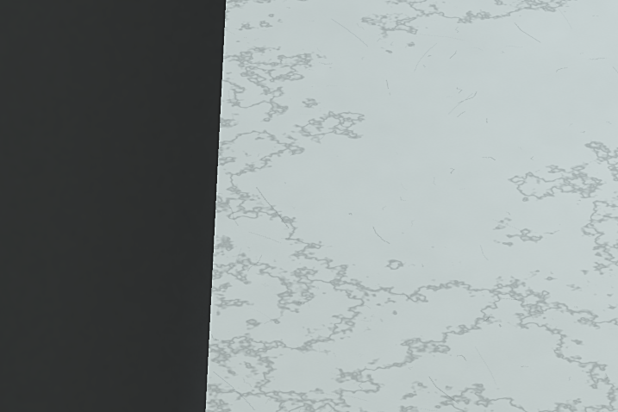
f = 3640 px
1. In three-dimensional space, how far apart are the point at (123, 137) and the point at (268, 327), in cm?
52.6cm
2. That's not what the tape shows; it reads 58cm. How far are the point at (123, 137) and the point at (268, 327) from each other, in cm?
58cm
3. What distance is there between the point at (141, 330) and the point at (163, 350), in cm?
0.9cm
